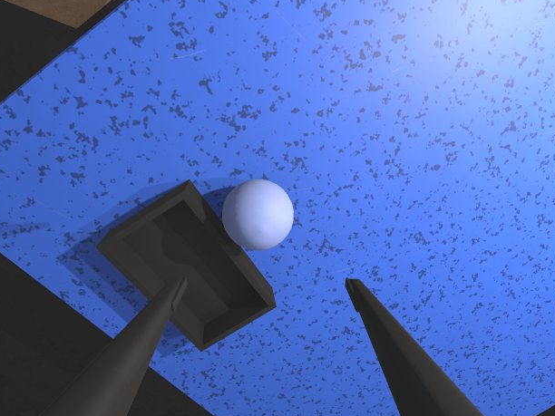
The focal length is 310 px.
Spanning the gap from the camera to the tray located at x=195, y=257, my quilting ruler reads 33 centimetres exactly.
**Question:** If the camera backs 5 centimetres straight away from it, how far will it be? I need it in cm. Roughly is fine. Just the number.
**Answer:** 38

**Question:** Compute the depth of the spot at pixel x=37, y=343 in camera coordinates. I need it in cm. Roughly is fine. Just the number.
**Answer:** 137

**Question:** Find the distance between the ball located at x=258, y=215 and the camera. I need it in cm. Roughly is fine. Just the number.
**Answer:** 26

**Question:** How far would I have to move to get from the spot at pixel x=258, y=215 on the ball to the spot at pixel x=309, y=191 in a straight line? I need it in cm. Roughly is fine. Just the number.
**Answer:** 9

